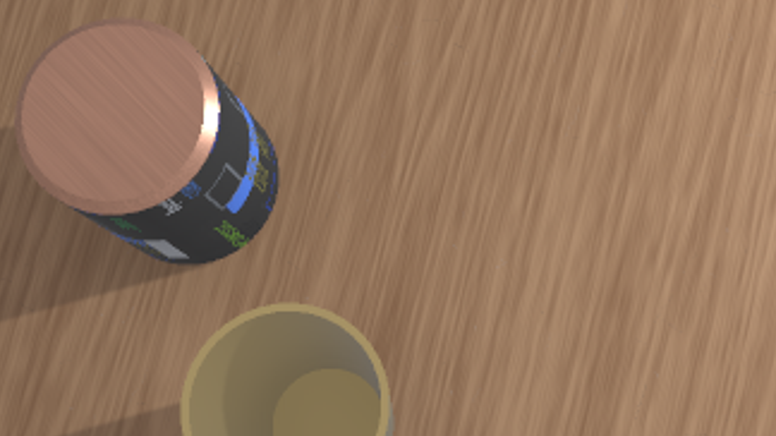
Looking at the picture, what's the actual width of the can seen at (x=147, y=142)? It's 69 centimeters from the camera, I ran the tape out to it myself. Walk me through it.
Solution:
Depth = 69.0 cm (from the question)
Edges: (98, 225), (202, 58)
Span in pixels = √((202 − 98)² + (225 − 58)²) = 197 px
Focal length ≈ 1540 px
Actual span = depth × span in pixels ÷ focal length = 69.0 × 197 ÷ 1540 = 8.8 cm
